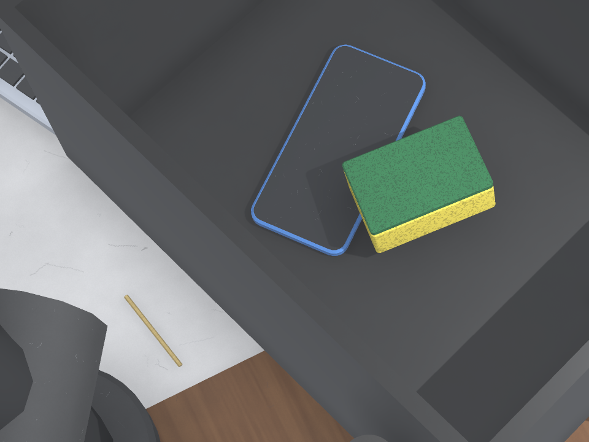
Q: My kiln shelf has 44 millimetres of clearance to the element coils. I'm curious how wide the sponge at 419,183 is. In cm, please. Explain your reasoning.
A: Depth ~ 102.5 cm
Edge pixels: (358, 208), (481, 158)
Size in pixels = sqrt((481 - 358)**2 + (208 - 158)**2) = 133 px
Focal length ~ 1500 px
Actual size = depth * size in pixels / focal length = 102.5 * 133 / 1500 = 9.1 cm
